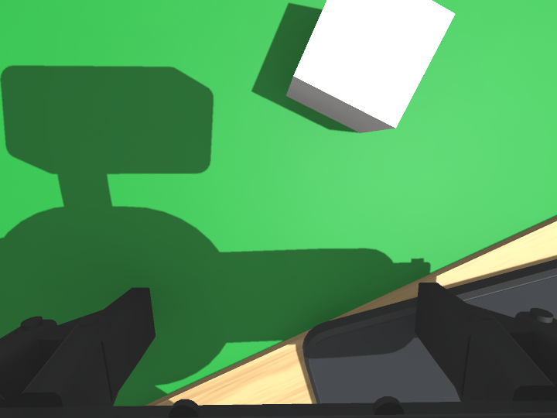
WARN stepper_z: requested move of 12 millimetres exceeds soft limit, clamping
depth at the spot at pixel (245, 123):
99 millimetres
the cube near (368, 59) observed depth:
70 millimetres
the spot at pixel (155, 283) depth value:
110 millimetres
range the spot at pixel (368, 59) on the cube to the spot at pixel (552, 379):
87 millimetres
